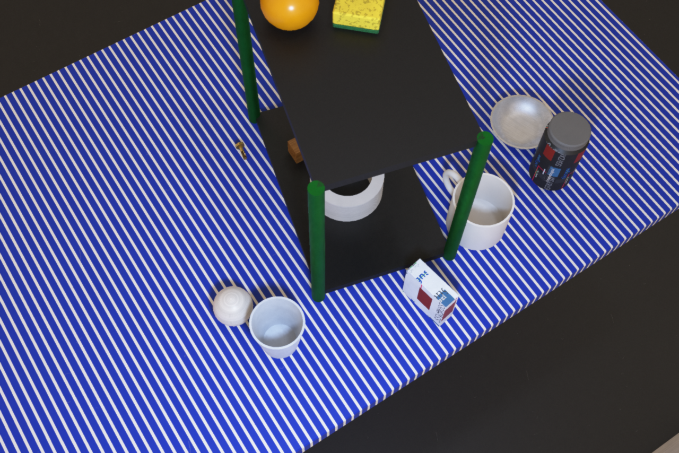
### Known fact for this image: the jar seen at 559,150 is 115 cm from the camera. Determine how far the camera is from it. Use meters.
1.15 m

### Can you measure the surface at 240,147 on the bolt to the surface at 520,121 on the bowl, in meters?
Approx. 0.422 m

